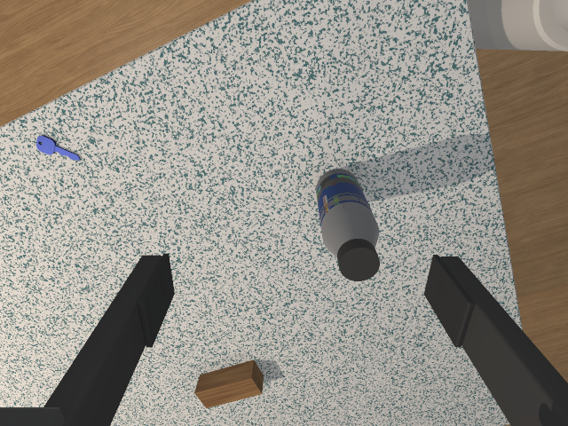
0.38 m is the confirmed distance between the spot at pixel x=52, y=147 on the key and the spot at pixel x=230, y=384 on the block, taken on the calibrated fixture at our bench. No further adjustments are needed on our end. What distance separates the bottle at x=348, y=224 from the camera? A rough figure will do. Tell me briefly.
The depth of the bottle at x=348, y=224 is 0.28 m.

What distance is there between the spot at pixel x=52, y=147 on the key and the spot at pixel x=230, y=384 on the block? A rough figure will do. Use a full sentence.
A straight line from the spot at pixel x=52, y=147 on the key to the spot at pixel x=230, y=384 on the block would be 0.38 m long.

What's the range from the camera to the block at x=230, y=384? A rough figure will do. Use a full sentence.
Measured from the camera, the block at x=230, y=384 is 0.5 m away.

